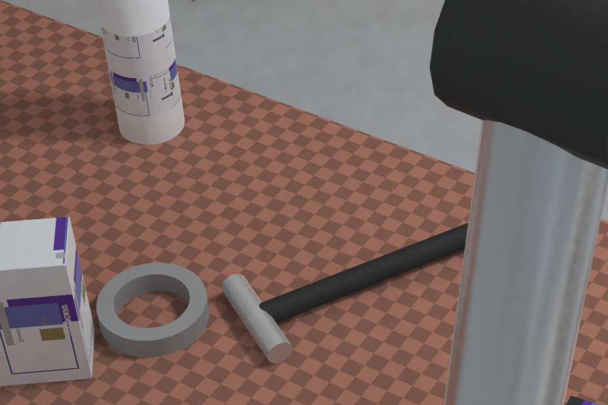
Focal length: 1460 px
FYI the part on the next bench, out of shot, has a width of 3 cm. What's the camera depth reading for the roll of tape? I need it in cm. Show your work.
Physical size ~ 10.8 cm
Opposite edges: (98, 319), (207, 300)
Size in pixels = sqrt((207 - 98)**2 + (319 - 300)**2) = 111 px
Depth = focal length * physical size / size in pixels = 1460 * 10.8 / 111 = 142.1 cm
